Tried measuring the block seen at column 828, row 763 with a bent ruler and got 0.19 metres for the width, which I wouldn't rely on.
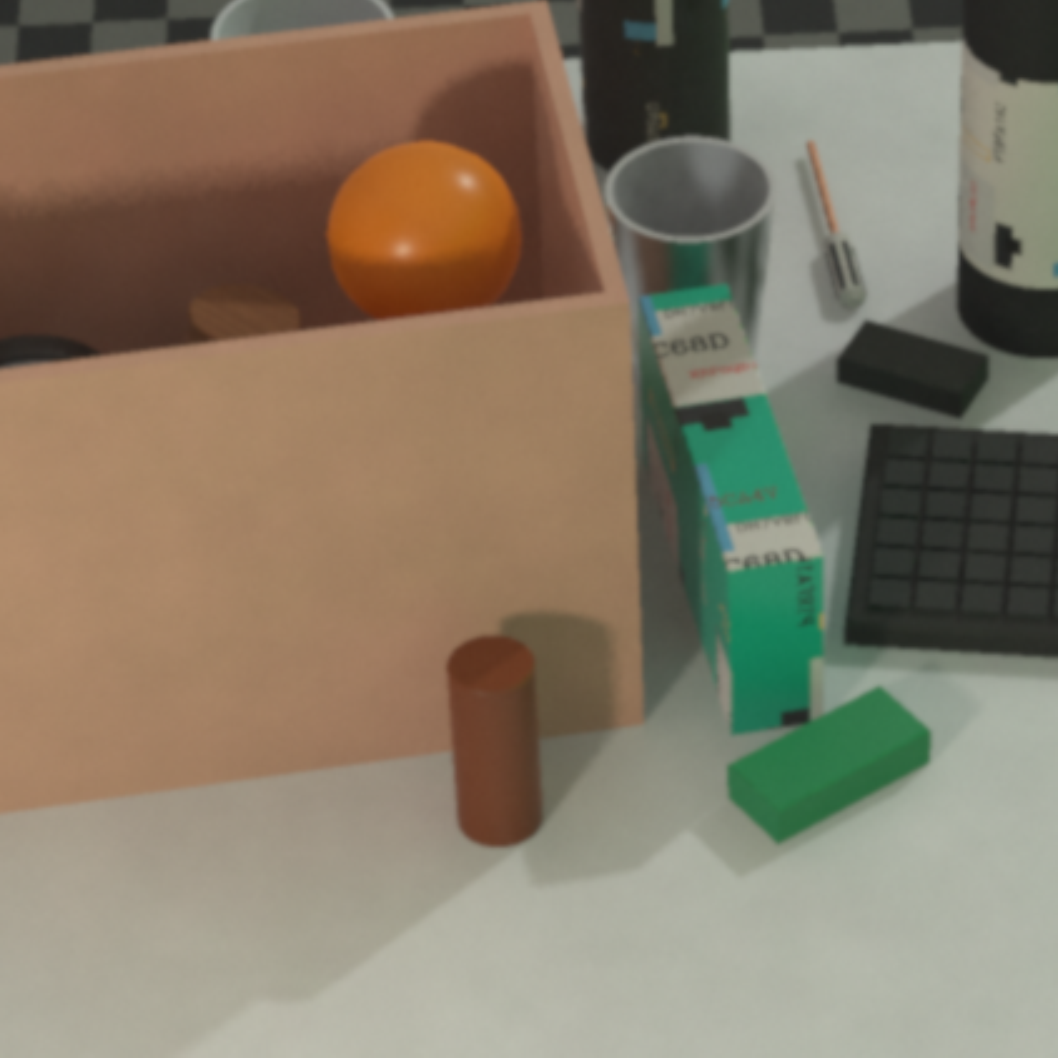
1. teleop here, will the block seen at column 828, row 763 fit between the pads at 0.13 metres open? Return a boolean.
True
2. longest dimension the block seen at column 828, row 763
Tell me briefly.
Around 0.08 metres long.
